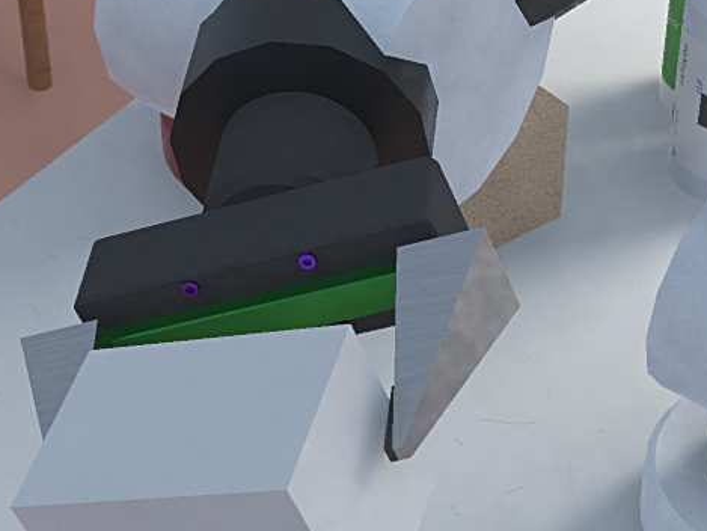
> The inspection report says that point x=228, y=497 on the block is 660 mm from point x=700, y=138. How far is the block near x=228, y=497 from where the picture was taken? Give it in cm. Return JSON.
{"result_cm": 45.7}
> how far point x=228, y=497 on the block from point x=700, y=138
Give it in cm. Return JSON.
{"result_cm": 66}
